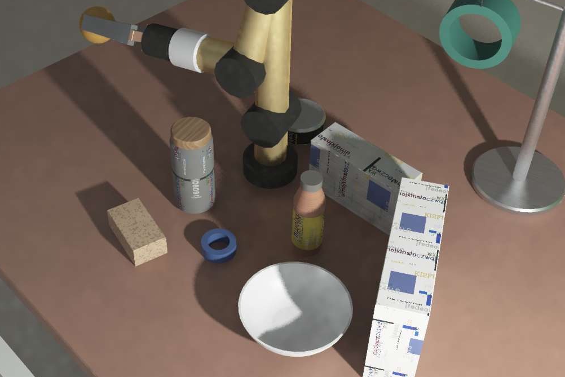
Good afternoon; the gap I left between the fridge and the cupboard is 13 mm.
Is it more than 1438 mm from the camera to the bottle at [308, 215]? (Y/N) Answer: N
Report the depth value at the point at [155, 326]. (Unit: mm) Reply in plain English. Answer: The range from the camera to the point at [155, 326] is 1167 mm.
